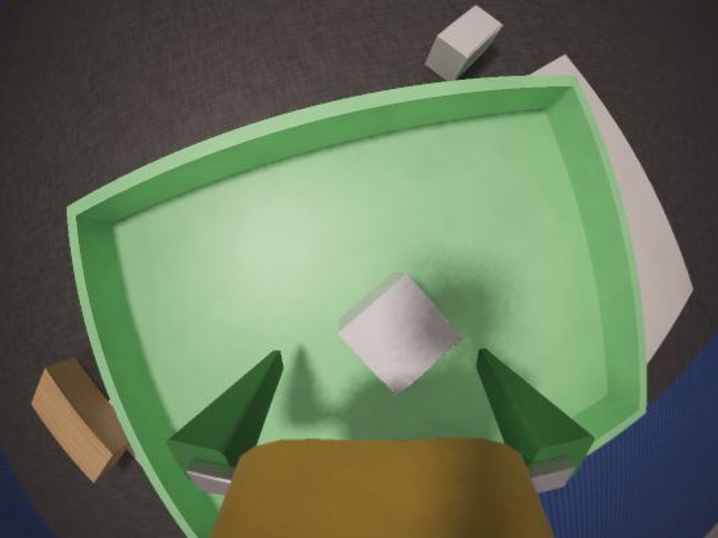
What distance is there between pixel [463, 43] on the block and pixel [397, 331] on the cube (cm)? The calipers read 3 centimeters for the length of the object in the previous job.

approx 15.4cm

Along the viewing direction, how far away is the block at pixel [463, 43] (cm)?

I'd estimate 14.1cm.

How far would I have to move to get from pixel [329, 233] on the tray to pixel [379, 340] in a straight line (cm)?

About 6.4cm apart.

